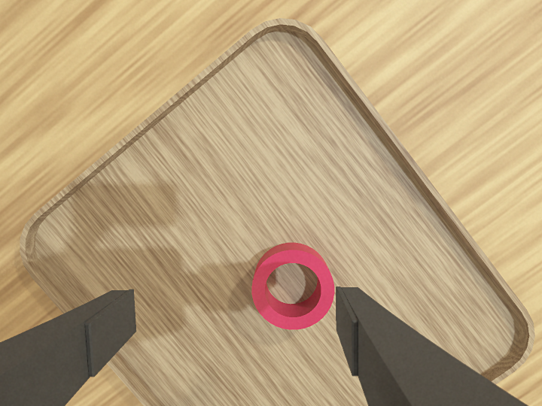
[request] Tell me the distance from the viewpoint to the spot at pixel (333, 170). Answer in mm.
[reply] 200
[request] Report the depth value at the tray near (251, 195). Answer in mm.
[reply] 203
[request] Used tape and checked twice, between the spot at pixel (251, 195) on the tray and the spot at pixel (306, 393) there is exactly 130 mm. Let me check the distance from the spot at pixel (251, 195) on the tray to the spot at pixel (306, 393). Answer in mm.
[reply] 130
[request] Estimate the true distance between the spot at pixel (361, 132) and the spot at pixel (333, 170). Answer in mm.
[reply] 27
